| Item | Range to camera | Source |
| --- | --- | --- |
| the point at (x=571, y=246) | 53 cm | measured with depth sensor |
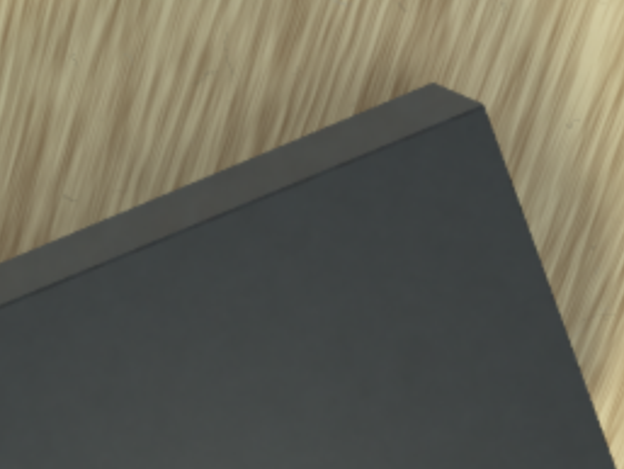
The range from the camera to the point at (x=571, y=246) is 53 cm.
